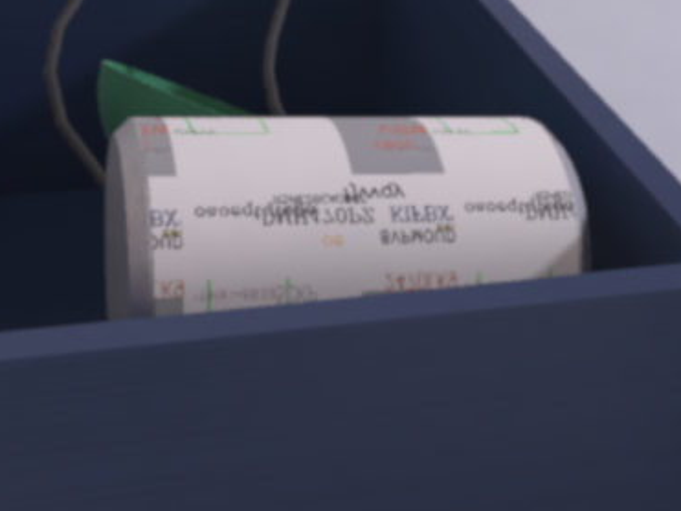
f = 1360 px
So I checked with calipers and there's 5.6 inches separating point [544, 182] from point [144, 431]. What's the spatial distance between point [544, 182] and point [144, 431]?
5.6 inches
